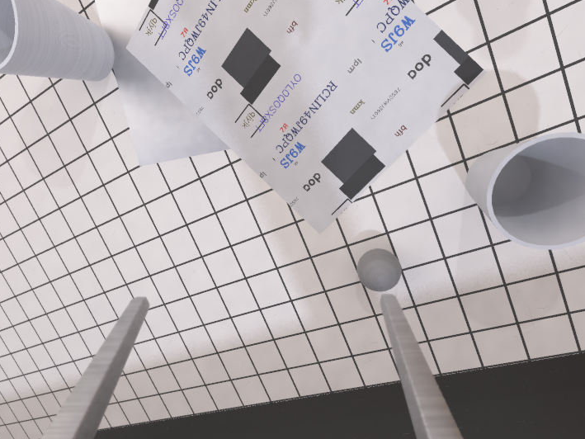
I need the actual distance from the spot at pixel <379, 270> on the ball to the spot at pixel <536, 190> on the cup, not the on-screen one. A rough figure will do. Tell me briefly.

approx 15 centimeters

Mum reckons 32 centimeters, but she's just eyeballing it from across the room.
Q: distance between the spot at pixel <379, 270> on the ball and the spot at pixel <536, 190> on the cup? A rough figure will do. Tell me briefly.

Roughly 15 centimeters.

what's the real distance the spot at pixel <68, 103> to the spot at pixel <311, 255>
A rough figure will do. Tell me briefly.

35 centimeters

